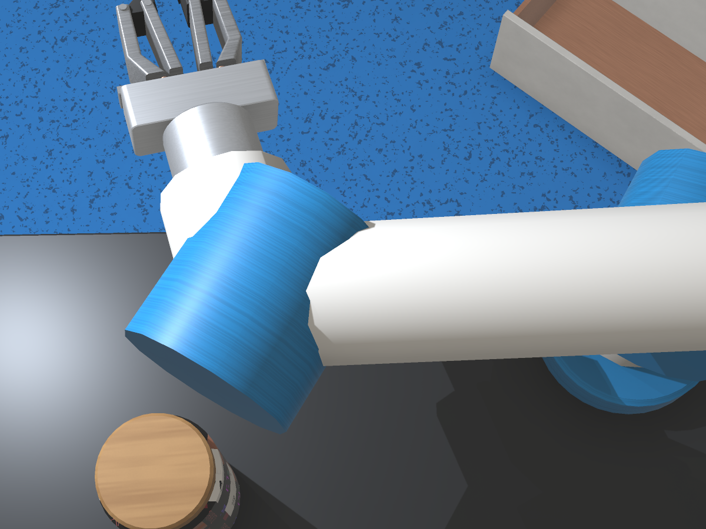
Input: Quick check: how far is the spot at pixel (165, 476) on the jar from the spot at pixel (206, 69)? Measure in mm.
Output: about 241 millimeters
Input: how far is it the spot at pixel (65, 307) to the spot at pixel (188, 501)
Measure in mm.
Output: about 246 millimeters
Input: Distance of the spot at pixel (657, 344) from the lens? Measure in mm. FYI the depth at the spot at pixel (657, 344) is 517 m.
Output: About 517 millimeters, going by the photo. Is 517 m a typo?
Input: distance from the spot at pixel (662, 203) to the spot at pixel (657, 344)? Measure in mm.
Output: about 133 millimeters
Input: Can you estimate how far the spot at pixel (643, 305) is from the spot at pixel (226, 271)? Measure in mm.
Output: about 202 millimeters
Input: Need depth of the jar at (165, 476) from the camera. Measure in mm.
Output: about 610 millimeters
